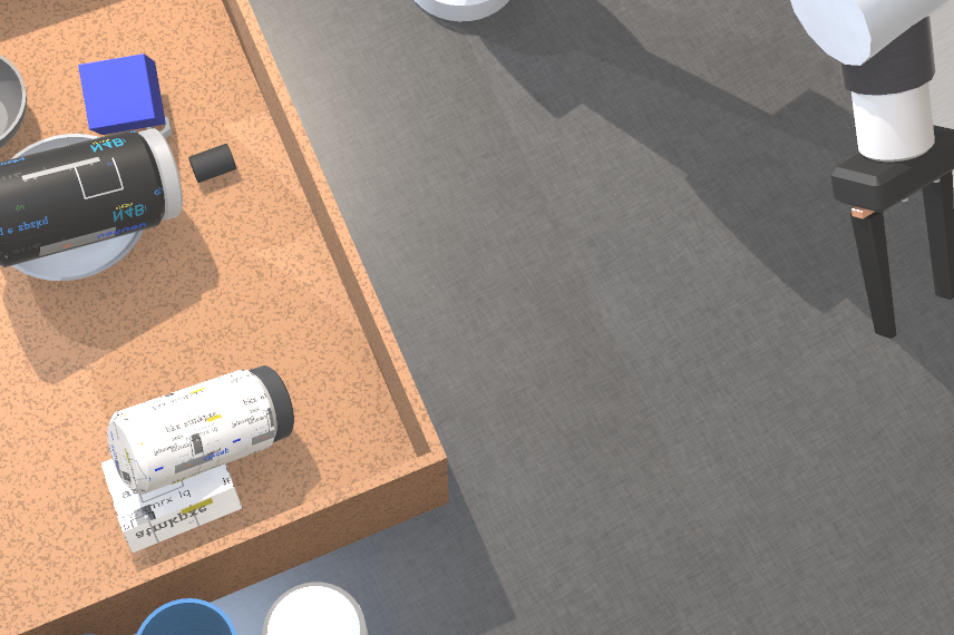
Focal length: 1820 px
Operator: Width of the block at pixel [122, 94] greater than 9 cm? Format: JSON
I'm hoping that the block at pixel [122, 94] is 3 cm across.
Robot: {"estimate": false}
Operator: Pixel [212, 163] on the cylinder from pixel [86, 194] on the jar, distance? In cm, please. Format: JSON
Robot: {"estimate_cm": 14}
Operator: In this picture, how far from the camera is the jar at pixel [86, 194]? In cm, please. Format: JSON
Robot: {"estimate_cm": 142}
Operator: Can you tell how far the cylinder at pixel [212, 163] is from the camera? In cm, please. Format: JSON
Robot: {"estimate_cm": 154}
